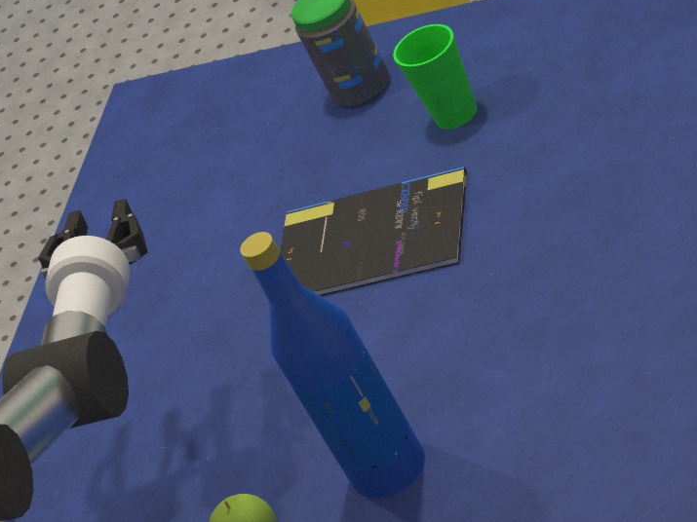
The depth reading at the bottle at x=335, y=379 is 6 ft.
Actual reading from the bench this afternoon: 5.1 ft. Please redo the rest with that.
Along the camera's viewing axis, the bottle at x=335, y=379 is 5.1 ft out.
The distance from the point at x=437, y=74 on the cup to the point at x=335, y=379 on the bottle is 1.5 ft.
